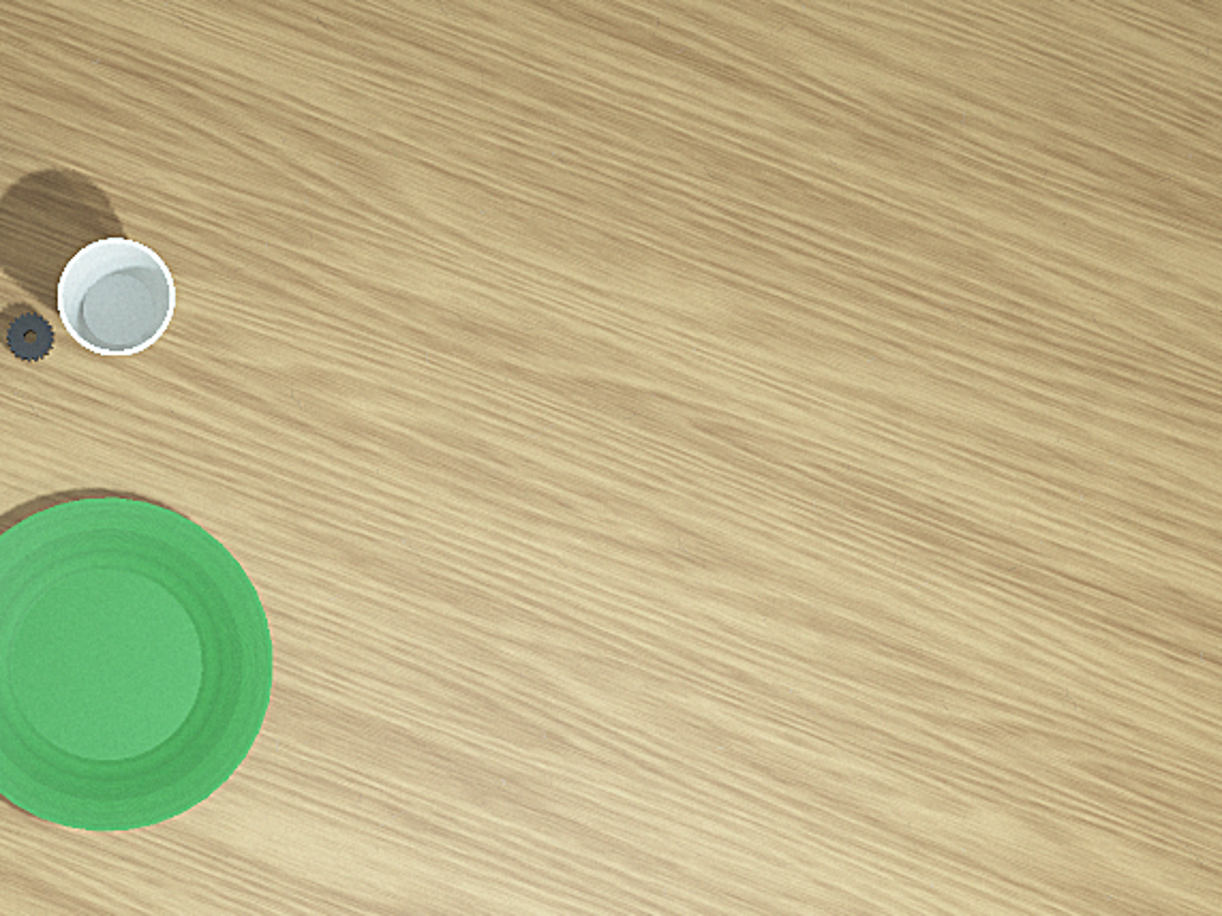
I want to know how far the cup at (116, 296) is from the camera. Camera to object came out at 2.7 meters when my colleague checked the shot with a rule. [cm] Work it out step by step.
Distance from the camera ~ 270.0 cm (as stated)
So the depth is 270.0 cm.
